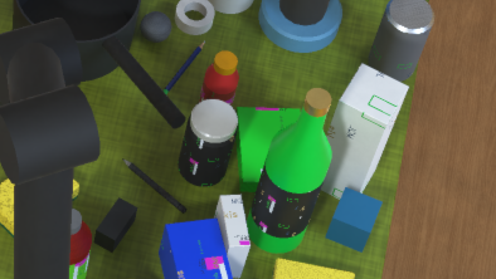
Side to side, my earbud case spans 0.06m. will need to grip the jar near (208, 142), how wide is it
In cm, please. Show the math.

Distance from the camera ≈ 236.8 cm
Endpoints: (184, 136), (230, 149)
Span in pixels = √((230 - 184)² + (149 - 136)²) = 48 px
Focal length ≈ 1870 px
Physical span = distance from the camera · span in pixels / focal length = 236.8 · 48 / 1870 = 6.1 cm
